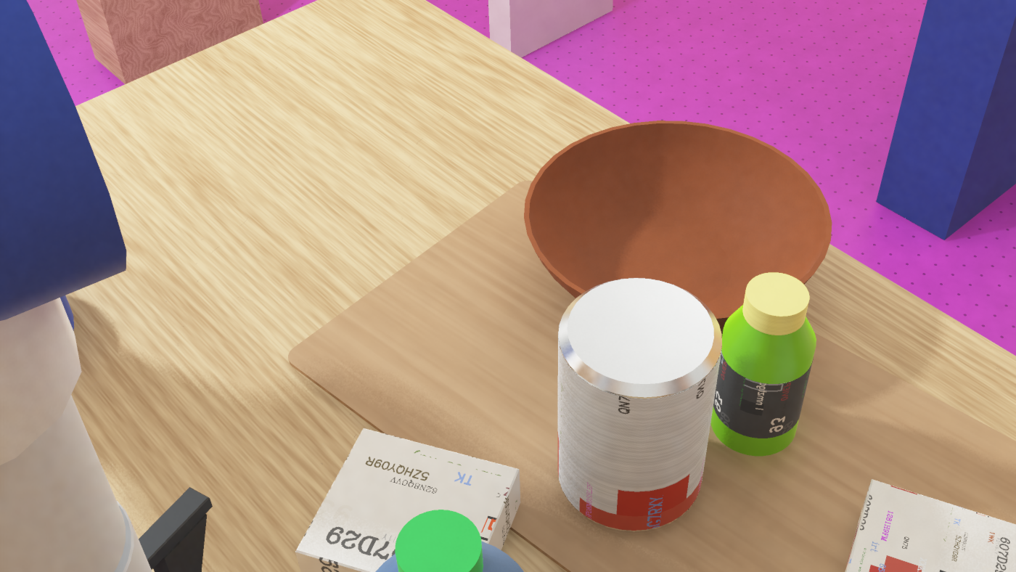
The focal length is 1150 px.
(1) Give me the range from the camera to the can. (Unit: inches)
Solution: 19.6 in
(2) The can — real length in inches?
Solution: 4.9 in
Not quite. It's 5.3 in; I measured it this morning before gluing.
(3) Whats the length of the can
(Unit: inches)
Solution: 5.3 in
